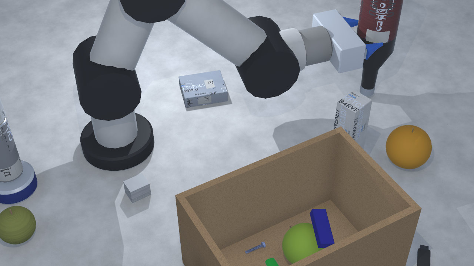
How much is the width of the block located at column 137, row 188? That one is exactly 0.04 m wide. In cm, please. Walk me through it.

Physical span = 4.0 cm (given)
No estimate is needed, so the answer is 4.0 cm.
